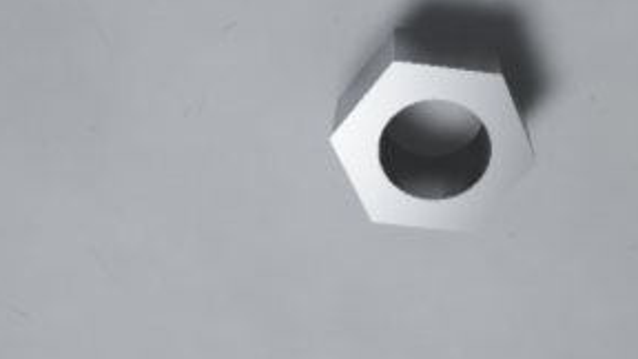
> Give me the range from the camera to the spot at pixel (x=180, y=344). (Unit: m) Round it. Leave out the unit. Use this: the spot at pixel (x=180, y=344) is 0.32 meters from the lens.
0.32
